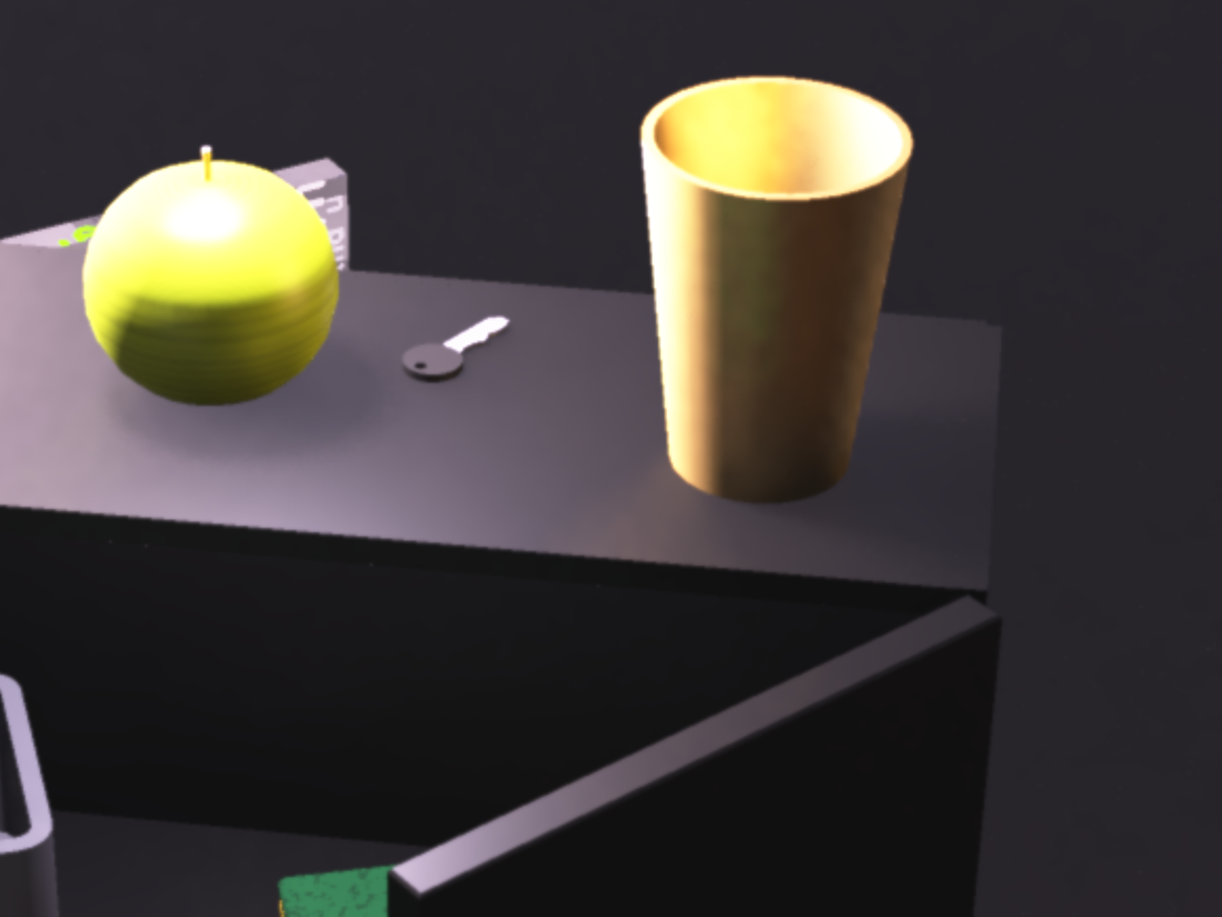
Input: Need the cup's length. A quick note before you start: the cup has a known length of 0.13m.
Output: 0.13m
